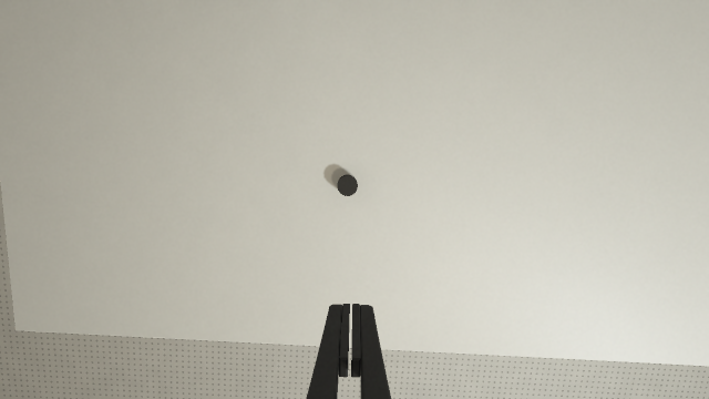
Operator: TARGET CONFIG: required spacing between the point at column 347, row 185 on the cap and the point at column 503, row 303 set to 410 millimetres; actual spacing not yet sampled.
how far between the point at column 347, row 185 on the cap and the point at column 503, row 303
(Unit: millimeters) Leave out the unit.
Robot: 225
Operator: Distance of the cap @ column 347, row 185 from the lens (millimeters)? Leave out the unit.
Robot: 384
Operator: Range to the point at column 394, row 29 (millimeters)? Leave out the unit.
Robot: 371
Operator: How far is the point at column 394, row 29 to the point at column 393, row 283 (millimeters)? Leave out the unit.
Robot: 267
